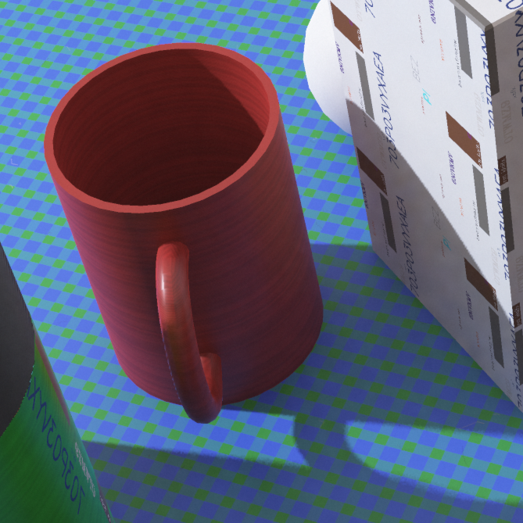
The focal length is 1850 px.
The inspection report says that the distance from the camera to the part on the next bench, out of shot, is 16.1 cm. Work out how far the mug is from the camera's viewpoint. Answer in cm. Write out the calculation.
Real span ≈ 7.4 cm
Edges: (84, 268), (298, 191)
Span in the image = √((298 − 84)² + (268 − 191)²) = 227 px
Depth = focal length × real span ÷ span in the image = 1850 × 7.4 ÷ 227 = 60.3 cm
